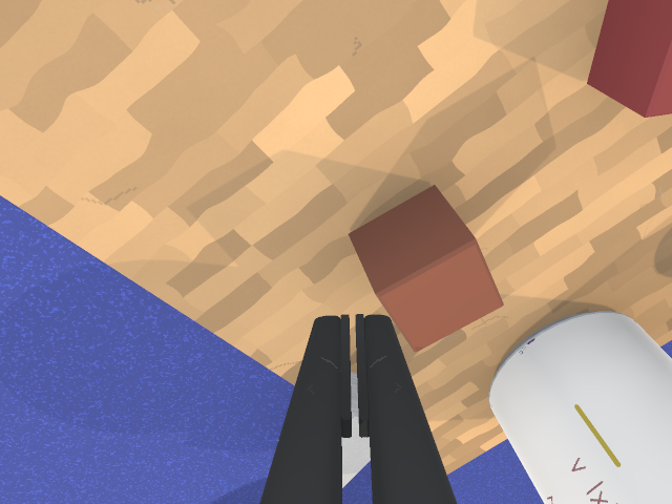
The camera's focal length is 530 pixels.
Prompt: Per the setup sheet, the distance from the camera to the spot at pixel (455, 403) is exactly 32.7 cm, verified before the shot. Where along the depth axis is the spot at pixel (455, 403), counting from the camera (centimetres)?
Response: 32.7 cm

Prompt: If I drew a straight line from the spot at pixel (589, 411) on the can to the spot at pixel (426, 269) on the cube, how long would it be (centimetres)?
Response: 12.9 cm

